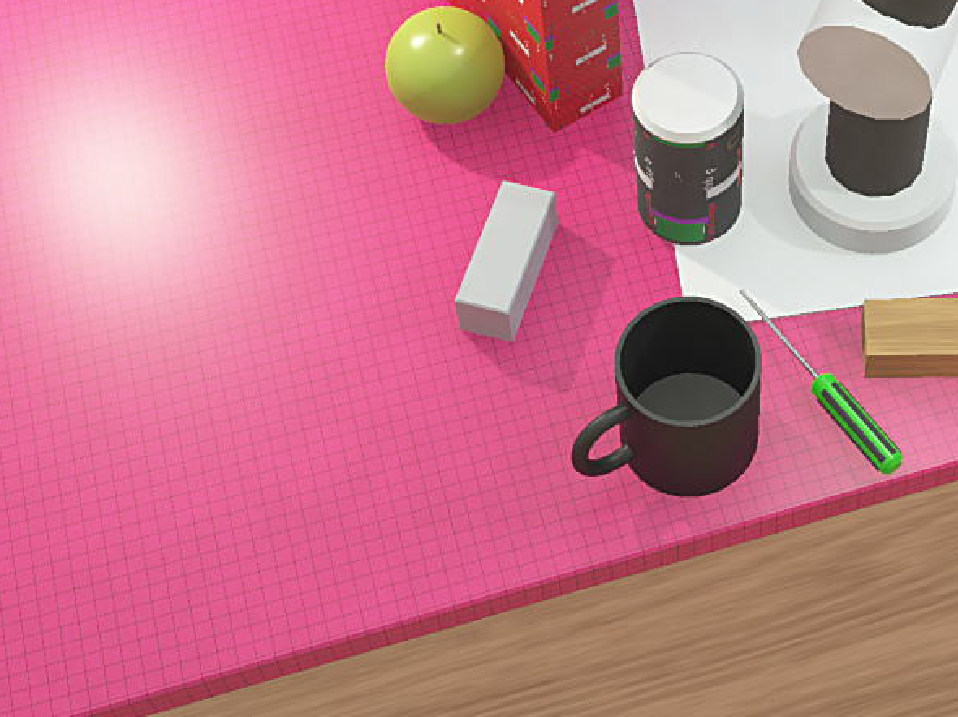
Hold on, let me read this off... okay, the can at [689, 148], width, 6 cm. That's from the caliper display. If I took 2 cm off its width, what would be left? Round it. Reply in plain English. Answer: It works out to 4 cm.
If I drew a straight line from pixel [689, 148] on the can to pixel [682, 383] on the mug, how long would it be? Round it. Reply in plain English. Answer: I get 14 cm.
